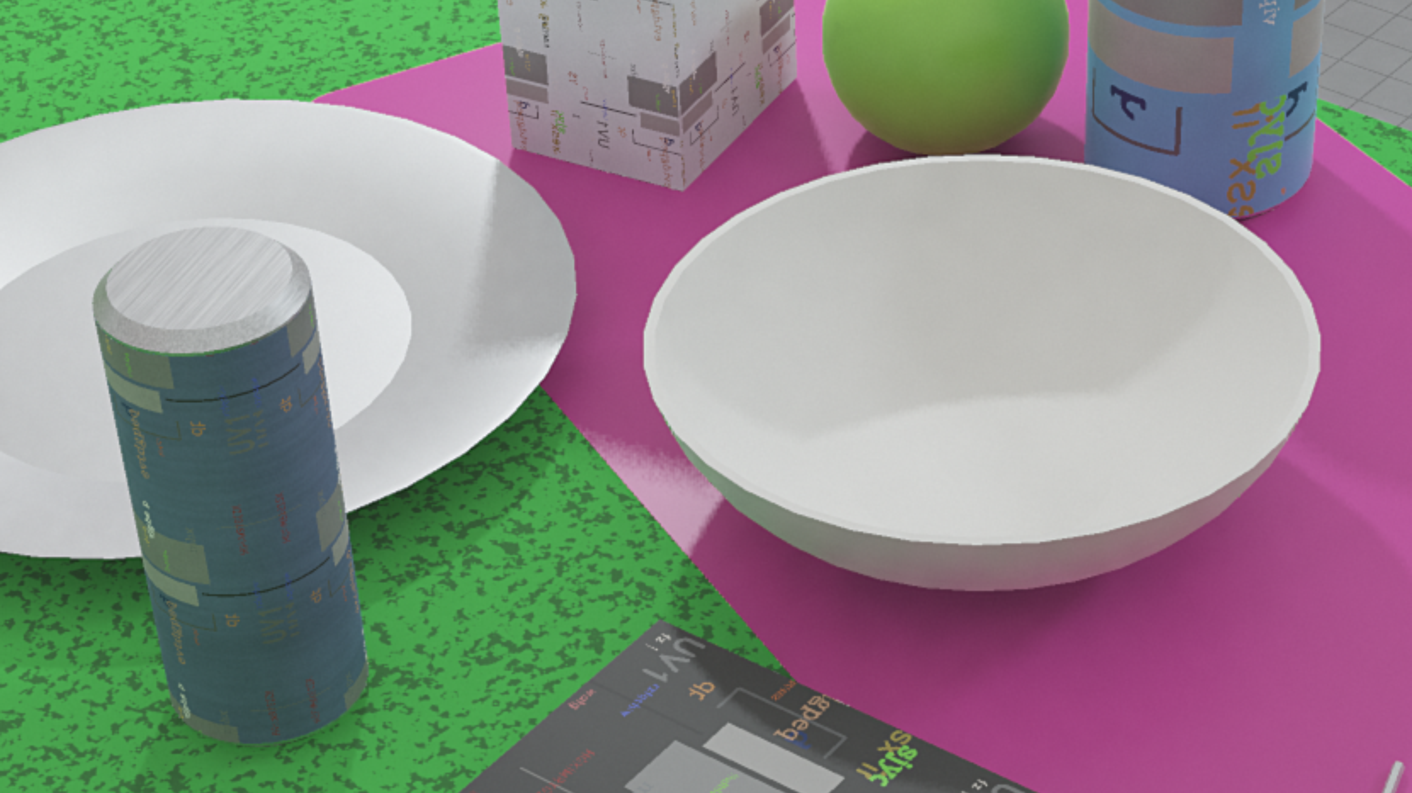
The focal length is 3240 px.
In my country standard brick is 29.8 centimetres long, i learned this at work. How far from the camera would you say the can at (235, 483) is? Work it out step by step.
Physical span ≈ 5.2 cm
Endpoints: (133, 507), (338, 466)
Span in the image = √((338 - 133)² + (507 - 466)²) = 209 px
Depth = focal length × physical span / span in the image = 3240 × 5.2 / 209 = 80.6 cm
